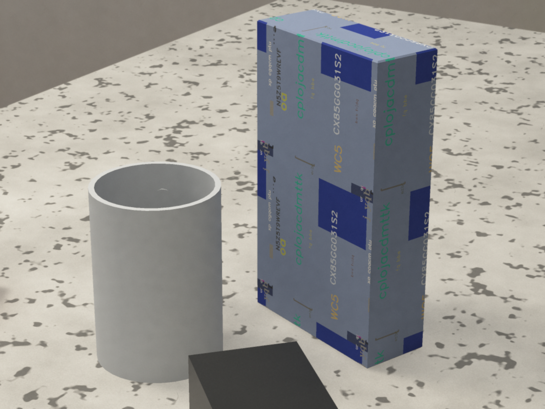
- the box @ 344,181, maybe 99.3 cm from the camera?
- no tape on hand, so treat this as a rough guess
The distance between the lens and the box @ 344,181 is 68.2 cm.
